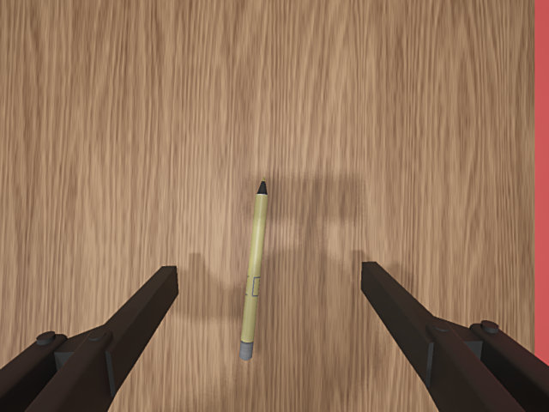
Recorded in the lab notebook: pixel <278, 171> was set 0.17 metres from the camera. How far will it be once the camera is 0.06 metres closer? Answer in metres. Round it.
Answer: 0.11 metres.
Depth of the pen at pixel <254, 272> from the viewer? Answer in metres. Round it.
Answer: 0.16 metres.
